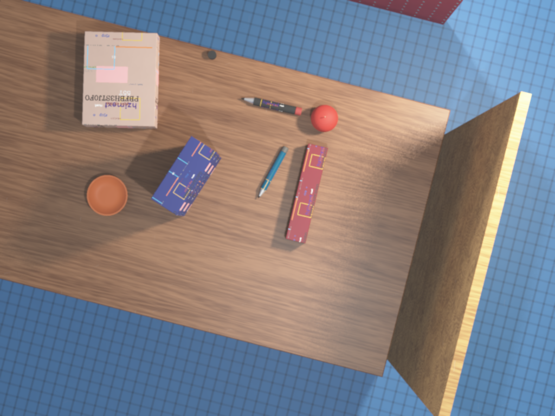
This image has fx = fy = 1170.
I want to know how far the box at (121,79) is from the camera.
Approximately 2.53 metres.
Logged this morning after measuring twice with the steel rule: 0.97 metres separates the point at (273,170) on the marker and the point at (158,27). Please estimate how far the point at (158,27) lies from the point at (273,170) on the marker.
0.97 metres.
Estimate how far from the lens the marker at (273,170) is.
Approximately 2.58 metres.
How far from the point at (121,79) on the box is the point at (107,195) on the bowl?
Approximately 0.26 metres.
